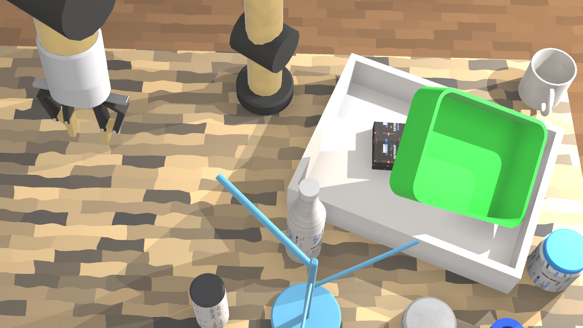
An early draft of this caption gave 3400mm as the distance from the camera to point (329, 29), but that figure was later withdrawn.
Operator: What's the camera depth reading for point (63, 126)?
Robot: 1420mm.
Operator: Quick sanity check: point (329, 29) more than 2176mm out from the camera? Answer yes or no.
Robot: Yes.
